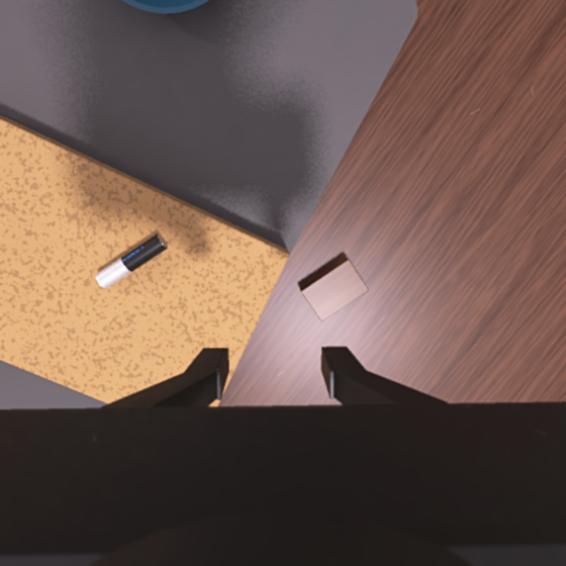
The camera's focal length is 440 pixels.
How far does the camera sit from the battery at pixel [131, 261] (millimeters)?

253

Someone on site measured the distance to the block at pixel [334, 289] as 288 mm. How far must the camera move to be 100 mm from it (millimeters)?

188

